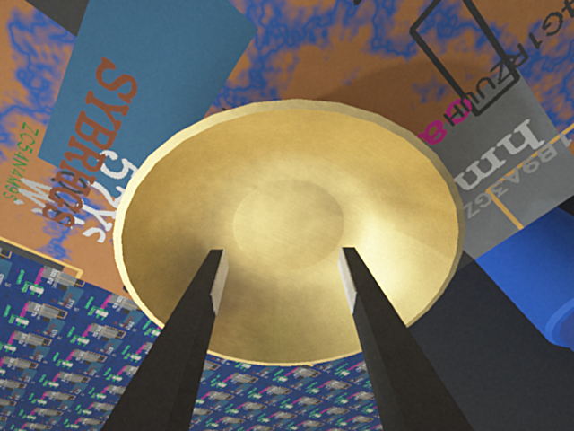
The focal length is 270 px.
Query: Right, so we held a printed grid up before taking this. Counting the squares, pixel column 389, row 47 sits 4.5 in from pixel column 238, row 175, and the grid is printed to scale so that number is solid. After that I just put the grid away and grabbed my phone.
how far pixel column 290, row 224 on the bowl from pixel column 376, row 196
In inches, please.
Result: Straight line: 2.6 in.
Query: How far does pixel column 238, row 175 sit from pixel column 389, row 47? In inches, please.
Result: It's 4.5 in.
